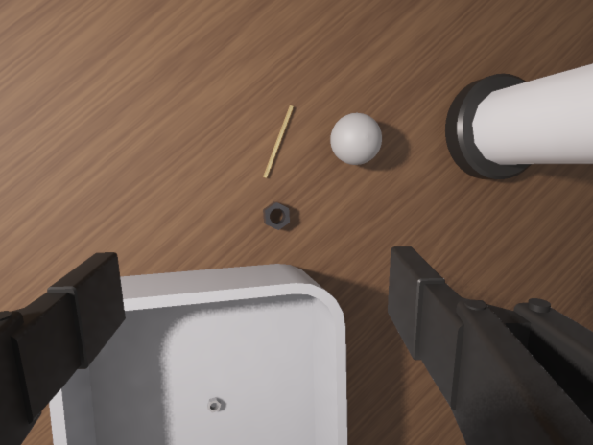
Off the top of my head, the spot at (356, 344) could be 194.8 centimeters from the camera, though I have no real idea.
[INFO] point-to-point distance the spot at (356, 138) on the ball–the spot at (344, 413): 19.9 centimeters
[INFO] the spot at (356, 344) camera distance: 35.8 centimeters
